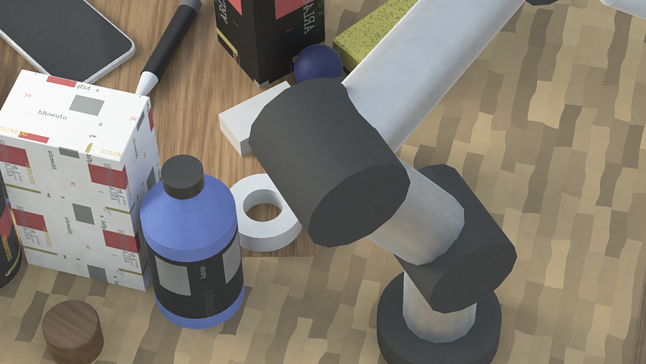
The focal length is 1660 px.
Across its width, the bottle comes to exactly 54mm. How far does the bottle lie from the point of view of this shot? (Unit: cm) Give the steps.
Actual size = 5.4 cm, as given
Edges: (146, 247), (238, 236)
Size in the image = √((238 - 146)² + (247 - 236)²) = 93 px
Distance = focal length · actual size / size in the image = 1660 · 5.4 / 93 = 96.4 cm
